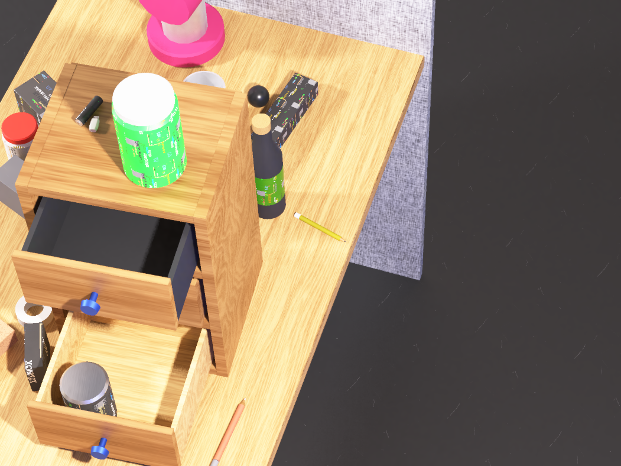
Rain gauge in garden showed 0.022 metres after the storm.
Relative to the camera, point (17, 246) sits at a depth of 2.8 metres.
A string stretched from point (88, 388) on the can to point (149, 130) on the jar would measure 0.5 metres.
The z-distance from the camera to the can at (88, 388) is 2.5 metres.
